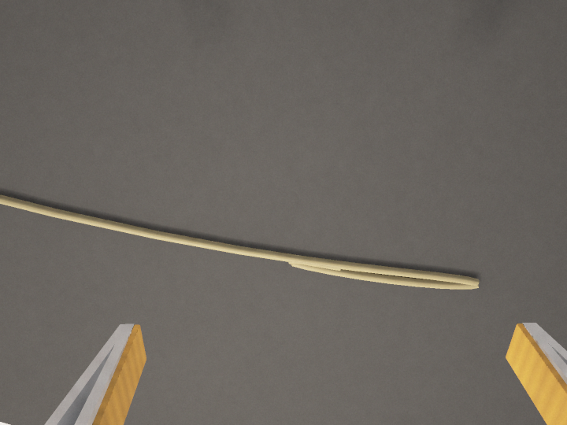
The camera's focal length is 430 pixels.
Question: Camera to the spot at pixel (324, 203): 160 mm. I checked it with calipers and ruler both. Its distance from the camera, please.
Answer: 160 mm

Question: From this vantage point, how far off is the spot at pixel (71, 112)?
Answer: Roughly 145 mm

